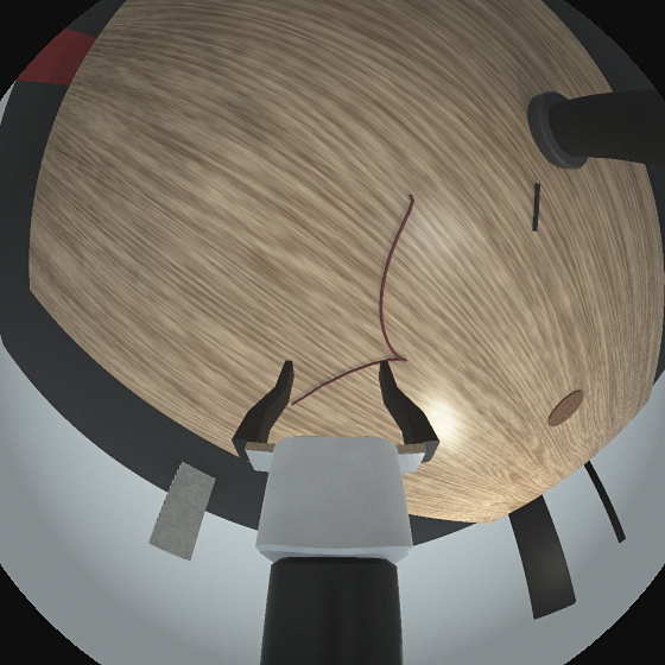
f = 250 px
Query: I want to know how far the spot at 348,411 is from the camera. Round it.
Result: 0.33 m
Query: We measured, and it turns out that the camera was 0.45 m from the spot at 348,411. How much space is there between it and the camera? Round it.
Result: 0.45 m
